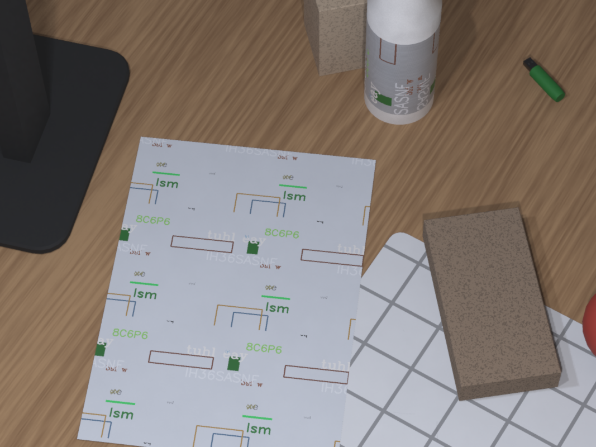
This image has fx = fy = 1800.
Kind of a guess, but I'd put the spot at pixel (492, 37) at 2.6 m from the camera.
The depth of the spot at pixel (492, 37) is 1.66 m.
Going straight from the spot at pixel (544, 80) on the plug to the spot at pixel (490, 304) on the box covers 0.25 m.
